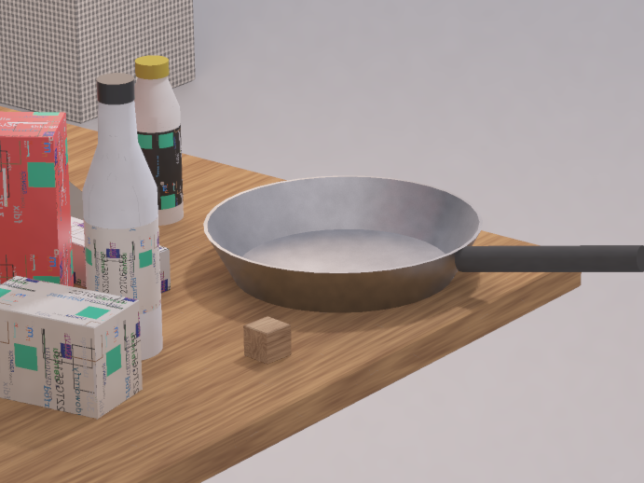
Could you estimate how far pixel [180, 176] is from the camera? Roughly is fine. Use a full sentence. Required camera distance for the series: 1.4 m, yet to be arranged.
The camera is separated from pixel [180, 176] by 3 m.
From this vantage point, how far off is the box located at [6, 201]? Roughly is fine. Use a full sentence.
Along the camera's viewing axis, the box located at [6, 201] is 2.7 m out.
